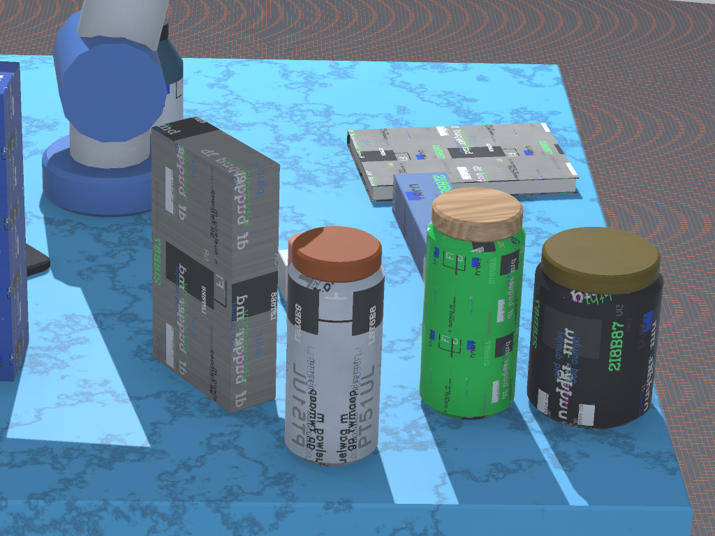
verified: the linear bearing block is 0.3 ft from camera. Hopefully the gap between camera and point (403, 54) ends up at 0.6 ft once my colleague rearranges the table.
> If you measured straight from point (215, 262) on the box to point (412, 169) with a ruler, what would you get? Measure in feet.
1.4 ft
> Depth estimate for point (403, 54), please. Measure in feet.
14.6 ft
